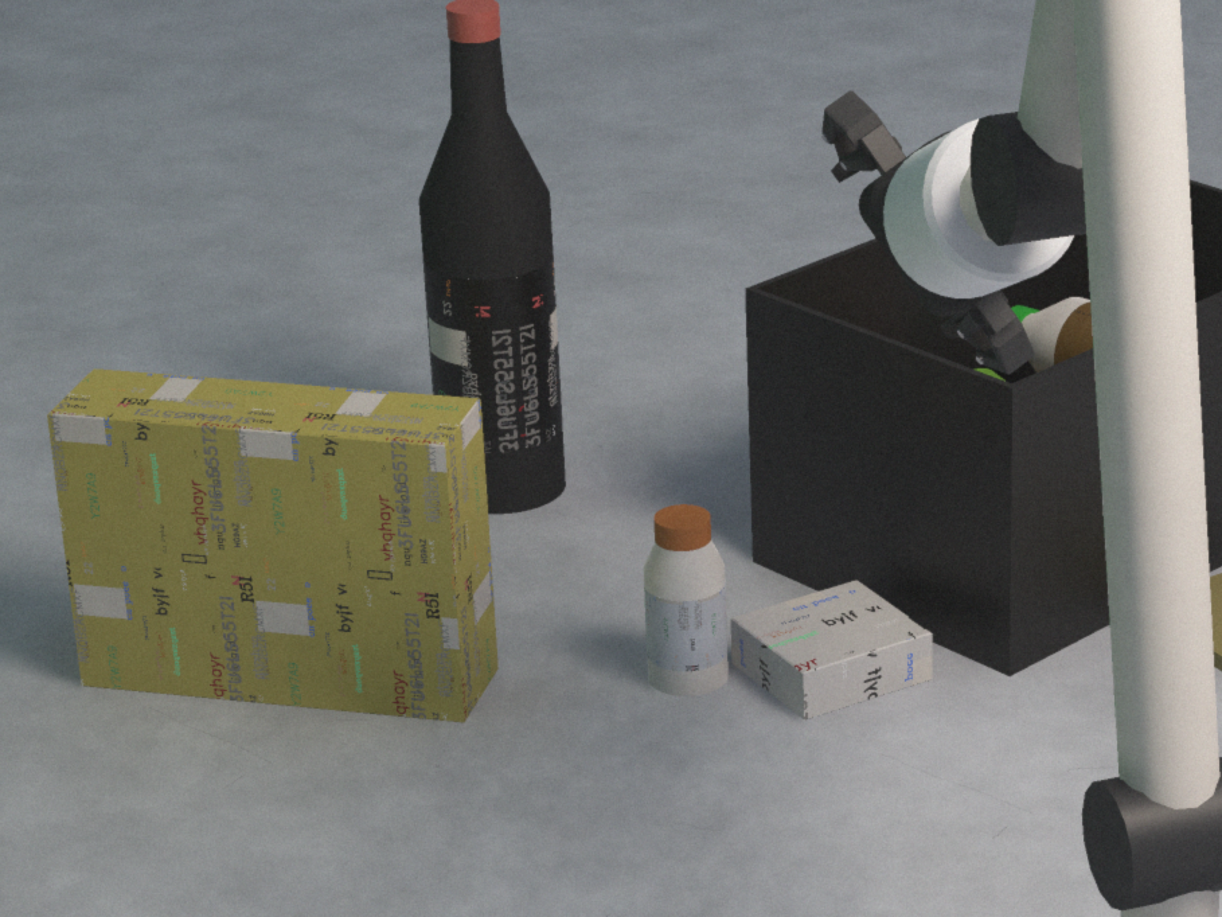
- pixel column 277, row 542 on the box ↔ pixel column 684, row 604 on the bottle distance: 0.21 m.
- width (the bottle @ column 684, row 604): 0.04 m.
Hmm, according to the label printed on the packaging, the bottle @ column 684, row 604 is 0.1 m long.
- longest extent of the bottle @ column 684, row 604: 0.1 m.
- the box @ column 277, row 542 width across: 0.22 m.
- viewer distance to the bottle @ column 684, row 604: 1.75 m.
